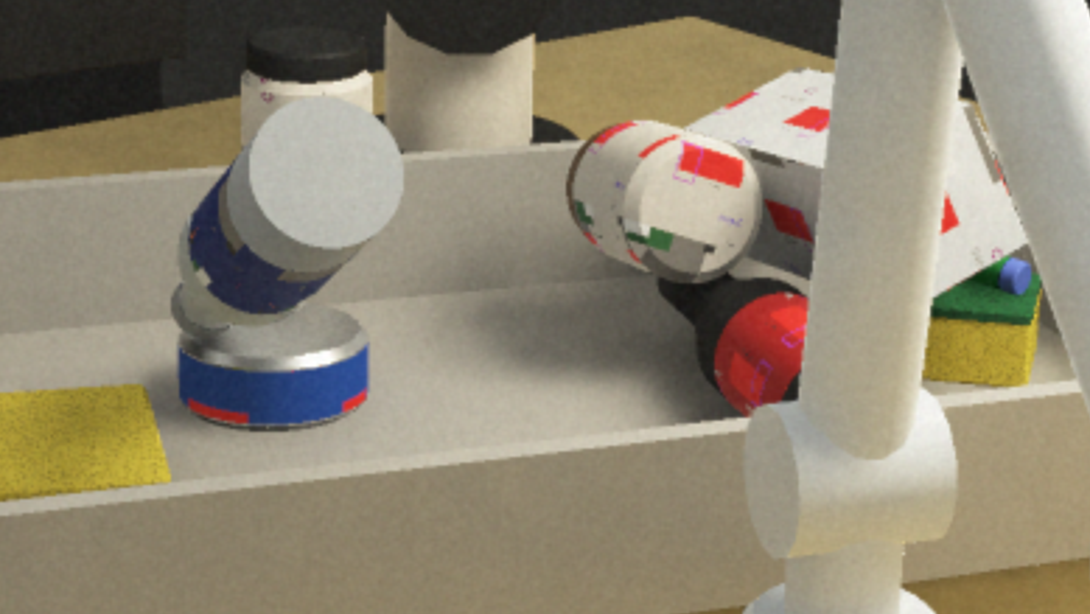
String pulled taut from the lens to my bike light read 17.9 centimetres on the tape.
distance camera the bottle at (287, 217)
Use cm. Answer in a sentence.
The bottle at (287, 217) has a depth from the camera of 114.1 centimetres.
